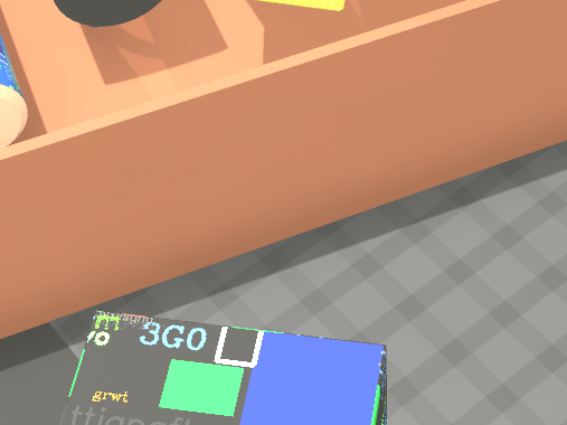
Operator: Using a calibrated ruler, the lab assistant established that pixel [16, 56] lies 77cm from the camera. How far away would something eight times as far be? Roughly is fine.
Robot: That comes to 616cm.
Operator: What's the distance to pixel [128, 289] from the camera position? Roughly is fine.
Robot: In camera coordinates, pixel [128, 289] has a depth of 68cm.
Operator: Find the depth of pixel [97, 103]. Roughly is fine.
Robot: In camera coordinates, pixel [97, 103] has a depth of 75cm.
